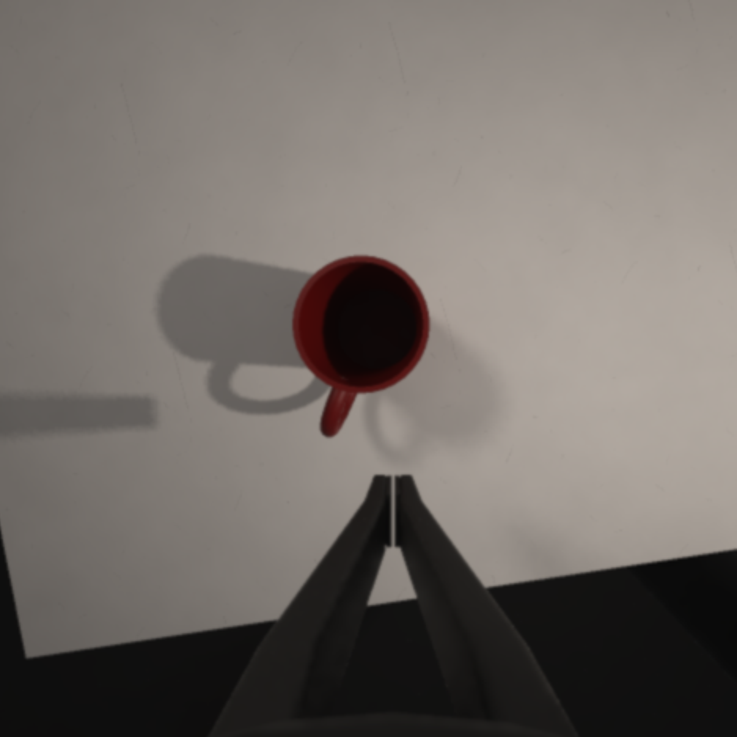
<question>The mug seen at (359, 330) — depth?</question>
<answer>about 0.262 m</answer>
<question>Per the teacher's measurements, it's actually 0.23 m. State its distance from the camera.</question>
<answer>0.23 m</answer>
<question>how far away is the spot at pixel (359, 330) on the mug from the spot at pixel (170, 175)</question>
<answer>about 0.167 m</answer>
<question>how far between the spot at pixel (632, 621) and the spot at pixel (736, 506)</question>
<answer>about 0.999 m</answer>
